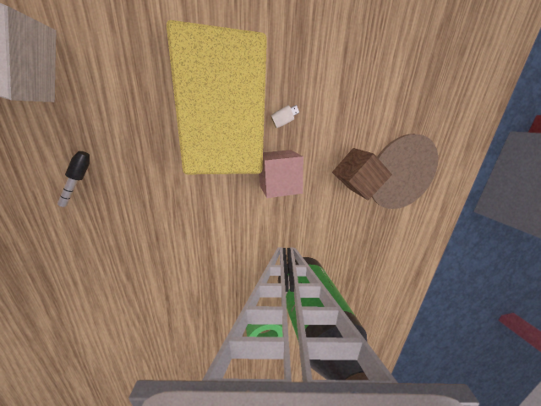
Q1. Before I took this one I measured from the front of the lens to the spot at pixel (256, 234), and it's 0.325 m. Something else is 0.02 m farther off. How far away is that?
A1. 0.345 m.

